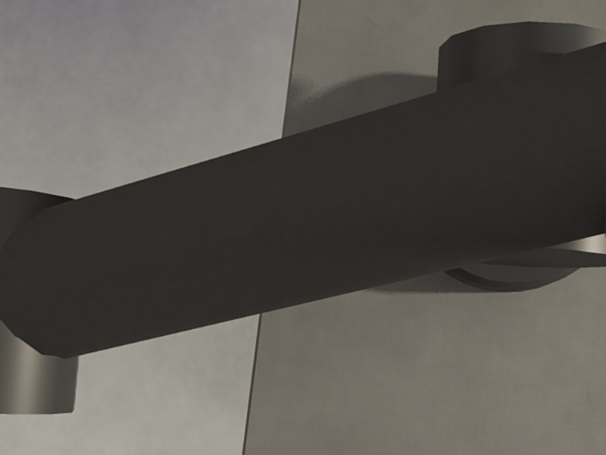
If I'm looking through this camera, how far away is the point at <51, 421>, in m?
1.5

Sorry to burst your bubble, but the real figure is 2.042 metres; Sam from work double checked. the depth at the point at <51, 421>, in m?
2.042

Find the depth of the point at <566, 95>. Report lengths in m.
0.559

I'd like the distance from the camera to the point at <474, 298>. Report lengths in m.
0.886

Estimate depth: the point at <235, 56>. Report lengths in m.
2.109

